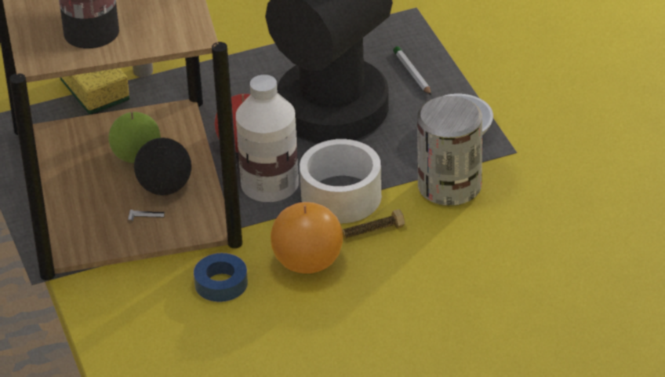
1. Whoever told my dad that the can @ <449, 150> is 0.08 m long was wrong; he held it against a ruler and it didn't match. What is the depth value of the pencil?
roughly 2.9 m
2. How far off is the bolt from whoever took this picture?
roughly 2.68 m
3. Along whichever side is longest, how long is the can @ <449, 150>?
roughly 0.13 m
